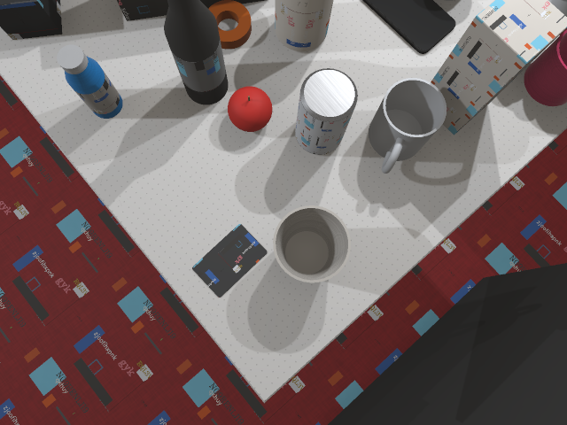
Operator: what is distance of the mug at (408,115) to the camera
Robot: 0.665 m
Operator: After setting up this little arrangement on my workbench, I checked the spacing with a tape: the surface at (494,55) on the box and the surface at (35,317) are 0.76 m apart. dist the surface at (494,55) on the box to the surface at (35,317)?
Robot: 0.76 m
